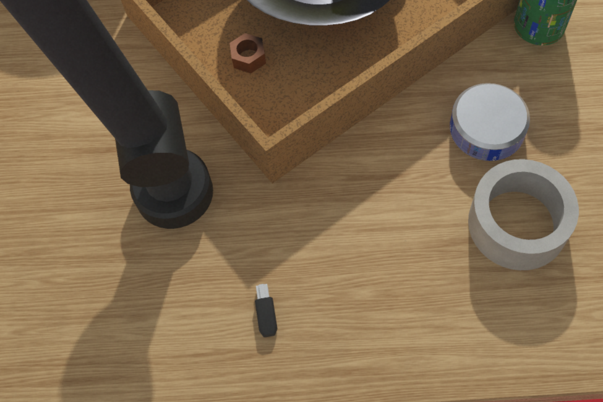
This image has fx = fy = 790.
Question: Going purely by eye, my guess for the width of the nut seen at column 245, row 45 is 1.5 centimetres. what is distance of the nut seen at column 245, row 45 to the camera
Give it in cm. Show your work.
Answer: Real size ≈ 3.8 cm
Opposite edges: (231, 55), (263, 51)
Size in pixels = √((263 − 231)² + (55 − 51)²) = 32 px
Distance from the camera = focal length × real size ÷ size in pixels = 790 × 3.8 ÷ 32 = 93.8 cm
